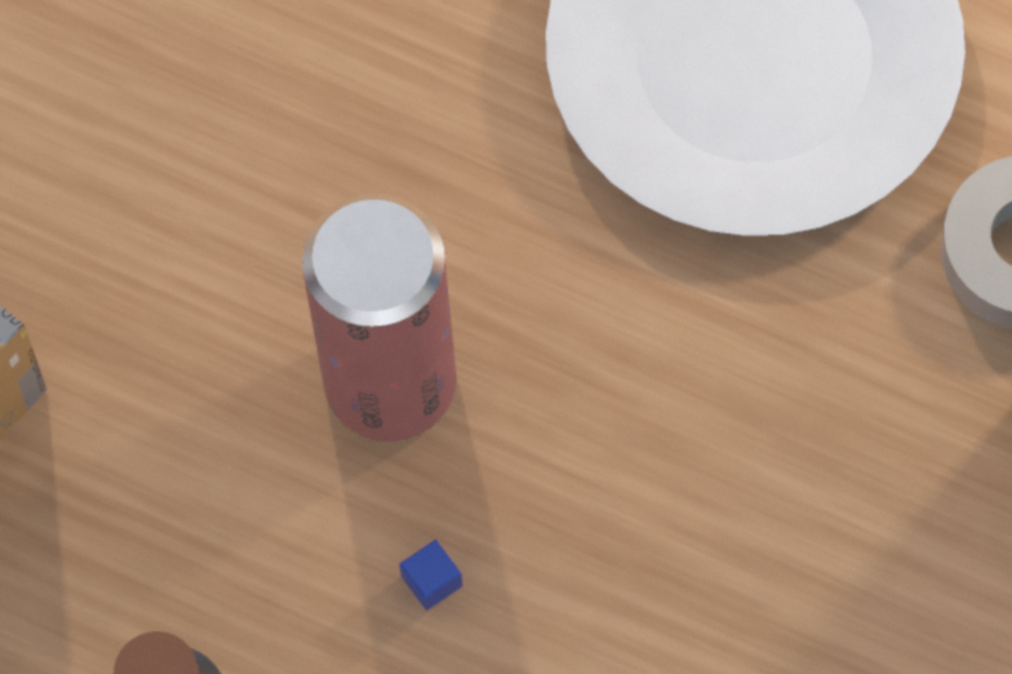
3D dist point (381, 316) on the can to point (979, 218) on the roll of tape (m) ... 0.3
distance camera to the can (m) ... 1.6
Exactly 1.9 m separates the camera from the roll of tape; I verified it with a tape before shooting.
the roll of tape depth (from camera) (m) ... 1.9
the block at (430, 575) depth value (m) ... 1.8
